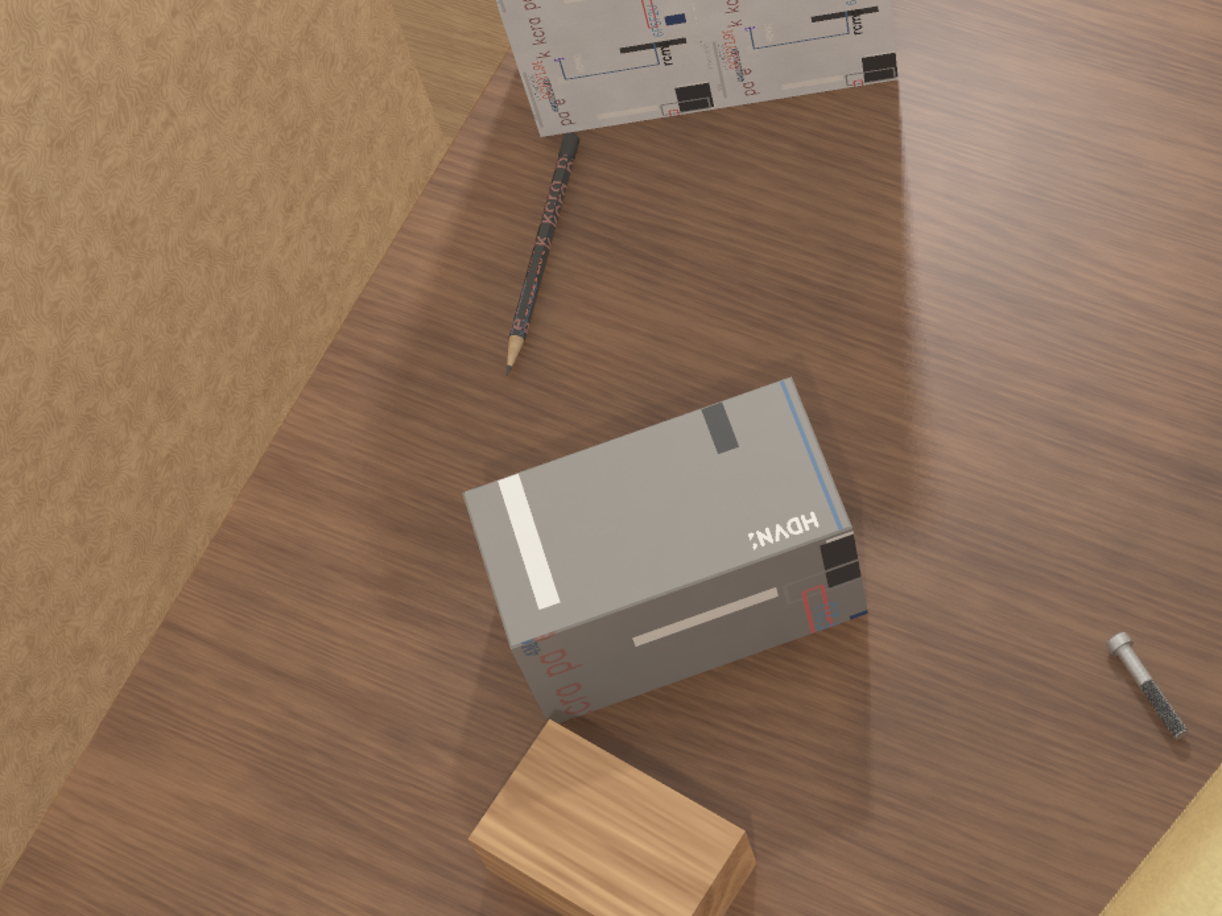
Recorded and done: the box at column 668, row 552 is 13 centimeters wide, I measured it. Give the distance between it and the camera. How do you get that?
Physical size = 13.0 cm (as stated)
Edges: (499, 611), (837, 492)
Size in the image = sqrt((837 - 499)^2 + (611 - 492)^2) = 358 px
Focal length: about 2440 px
Distance = focal length * physical size / size in the image = 2440 * 13.0 / 358 = 88.6 cm
